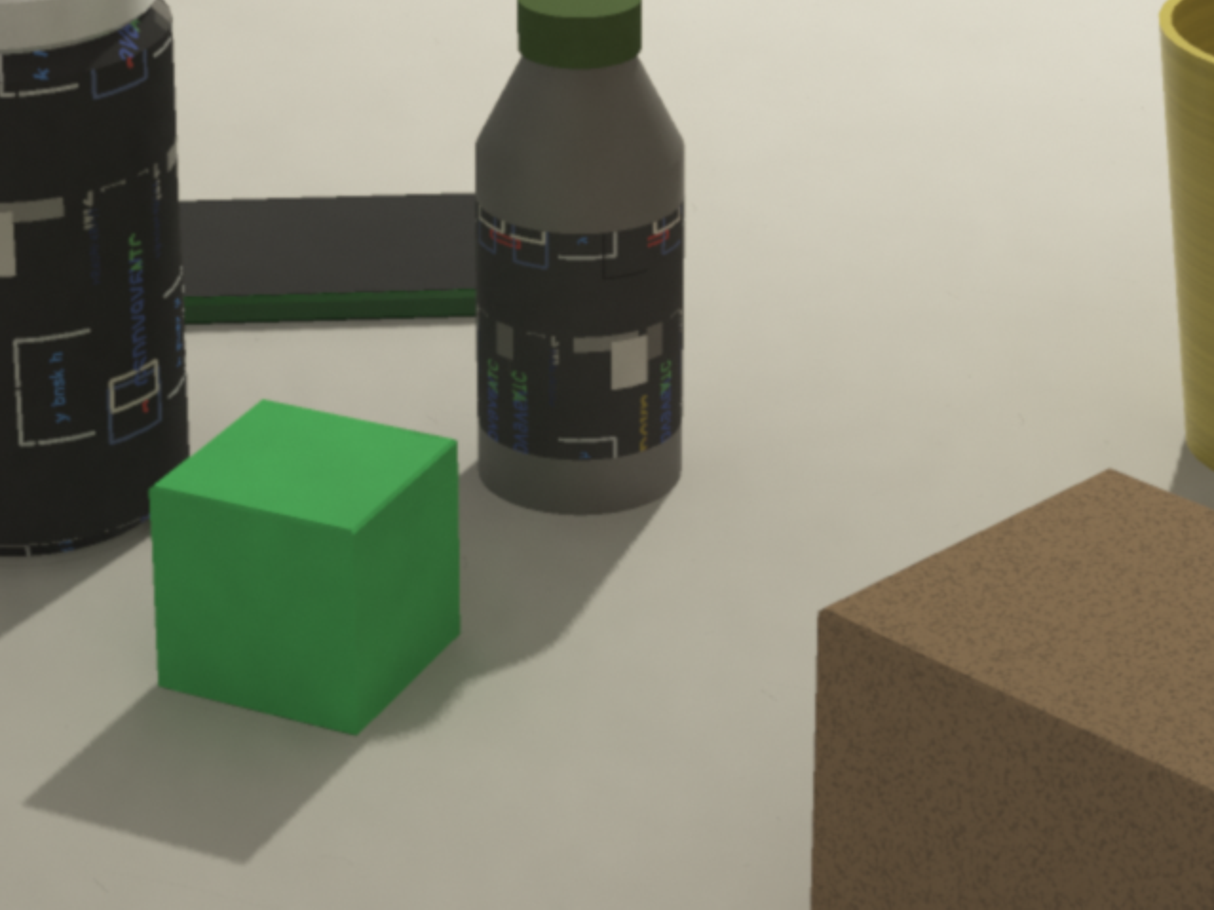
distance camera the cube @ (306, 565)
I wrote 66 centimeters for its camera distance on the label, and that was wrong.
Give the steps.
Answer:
Physical span ≈ 7.4 cm
Edge pixels: (153, 534), (458, 598)
Apparent span = √((458 - 153)² + (598 - 534)²) = 312 px
Focal length ≈ 3890 px
Distance from the camera = focal length × physical span / apparent span = 3890 × 7.4 / 312 = 92.3 cm
